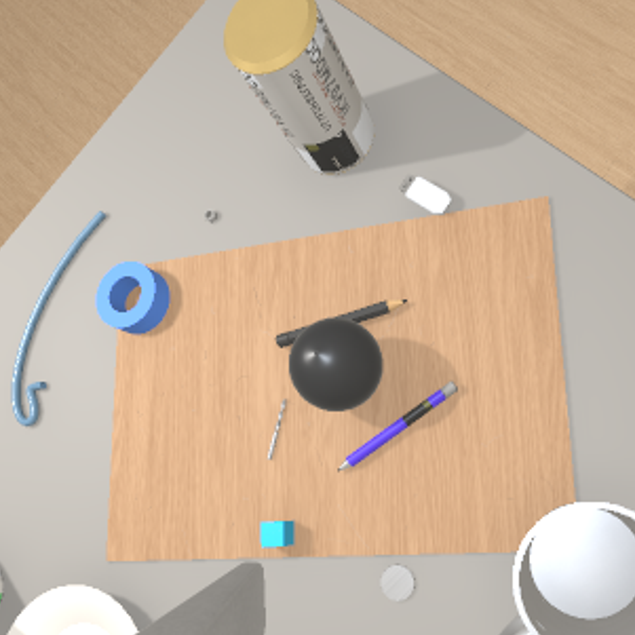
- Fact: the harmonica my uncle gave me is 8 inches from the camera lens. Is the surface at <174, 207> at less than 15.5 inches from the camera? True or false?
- False.
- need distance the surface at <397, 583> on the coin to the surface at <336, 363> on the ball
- 6.4 inches.
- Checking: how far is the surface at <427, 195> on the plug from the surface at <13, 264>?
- 16.1 inches.
